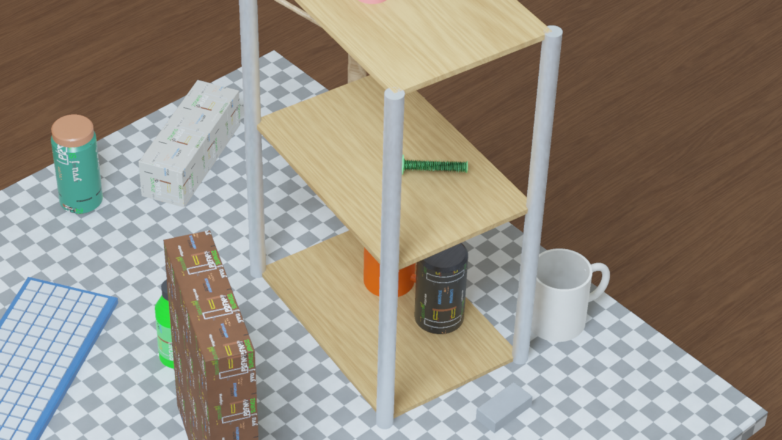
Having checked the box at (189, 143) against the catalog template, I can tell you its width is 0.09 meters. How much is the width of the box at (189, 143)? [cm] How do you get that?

Actual size ≈ 9.0 cm, as given
There's nothing to calculate: the width is 9.0 cm.
